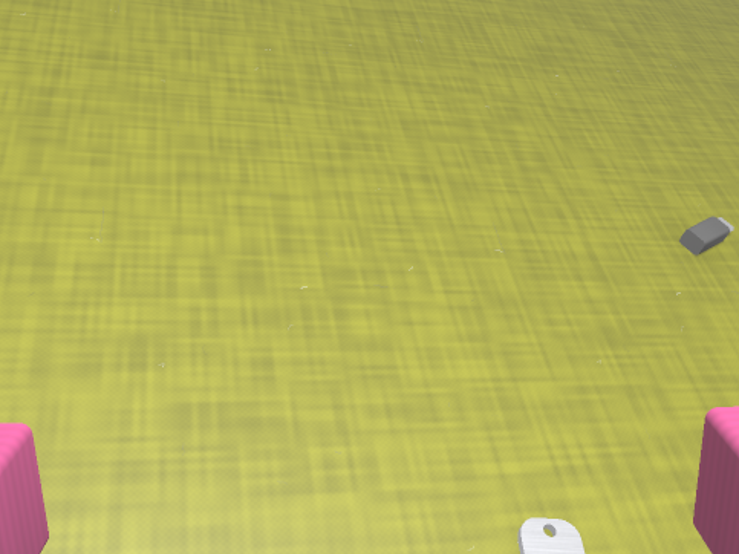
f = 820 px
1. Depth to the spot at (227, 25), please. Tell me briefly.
Seen from the camera, the spot at (227, 25) lies at a depth of 0.4 metres.
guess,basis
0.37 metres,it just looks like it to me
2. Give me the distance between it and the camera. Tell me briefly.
Measured from the camera, the spot at (227, 25) is 0.4 metres away.
